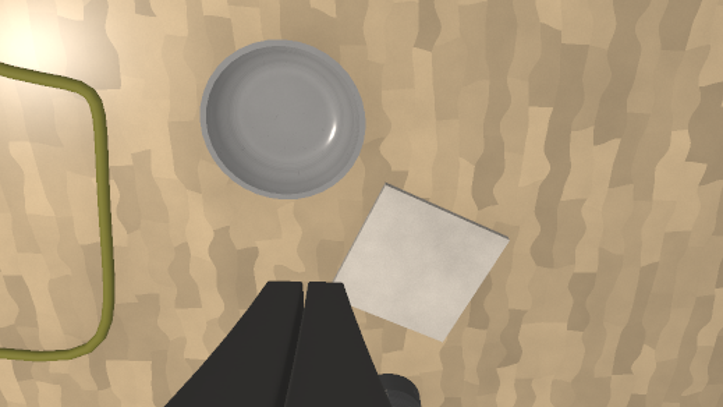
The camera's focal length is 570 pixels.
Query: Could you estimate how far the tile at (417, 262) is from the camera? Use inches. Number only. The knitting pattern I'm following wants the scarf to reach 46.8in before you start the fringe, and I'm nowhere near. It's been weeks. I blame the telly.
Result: 13.1
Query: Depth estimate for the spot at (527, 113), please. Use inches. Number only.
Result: 11.8
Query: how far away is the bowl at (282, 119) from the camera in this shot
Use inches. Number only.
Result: 11.7
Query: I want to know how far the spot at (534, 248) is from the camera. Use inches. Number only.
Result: 13.2
